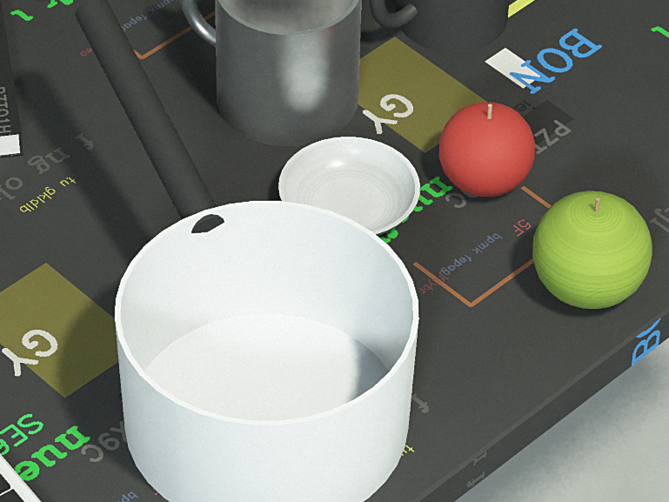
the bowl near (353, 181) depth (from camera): 1.94 m
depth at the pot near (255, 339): 1.84 m
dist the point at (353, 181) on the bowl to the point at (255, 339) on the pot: 0.15 m
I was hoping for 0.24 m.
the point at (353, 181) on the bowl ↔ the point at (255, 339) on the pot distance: 0.15 m
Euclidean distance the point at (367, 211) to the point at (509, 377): 0.15 m
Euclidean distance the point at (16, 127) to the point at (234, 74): 0.14 m
